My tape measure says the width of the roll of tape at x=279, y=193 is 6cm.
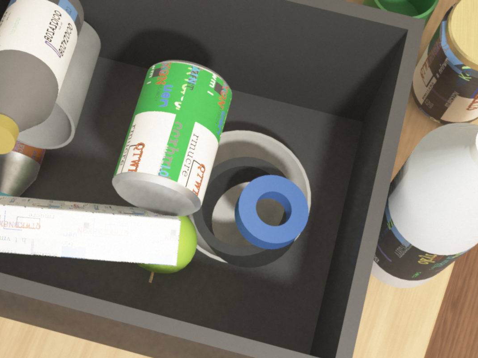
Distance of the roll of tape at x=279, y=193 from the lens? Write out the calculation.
Physical size = 6.0 cm (from the question)
Edge pixels: (244, 188), (297, 235)
Apparent size = sqrt((297 - 244)^2 + (235 - 188)^2) = 71 px
Focal length ≈ 940 px
Distance from the camera = focal length * physical size / apparent size = 940 * 6.0 / 71 = 79.4 cm
